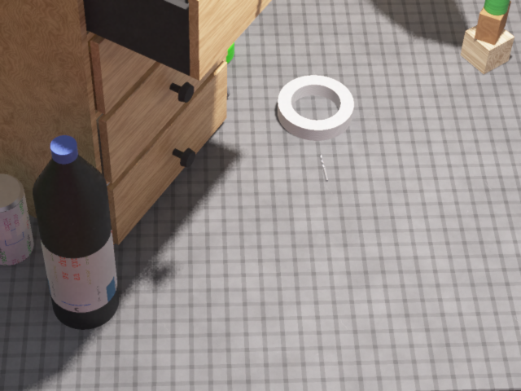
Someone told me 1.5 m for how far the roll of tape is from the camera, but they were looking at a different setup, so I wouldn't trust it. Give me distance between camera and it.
1.81 m
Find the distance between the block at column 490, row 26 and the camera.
1.86 m
